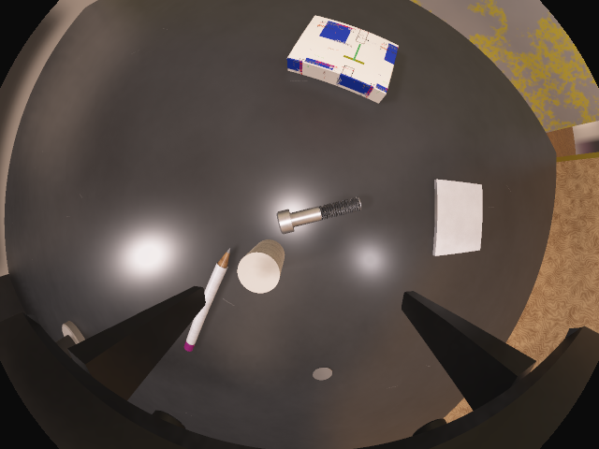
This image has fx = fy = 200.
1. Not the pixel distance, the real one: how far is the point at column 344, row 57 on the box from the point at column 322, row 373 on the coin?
318 mm.
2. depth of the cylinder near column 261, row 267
123 mm.
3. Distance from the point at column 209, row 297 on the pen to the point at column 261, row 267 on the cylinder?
83 mm.
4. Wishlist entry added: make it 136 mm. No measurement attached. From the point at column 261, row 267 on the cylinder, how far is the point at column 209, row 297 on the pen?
83 mm.
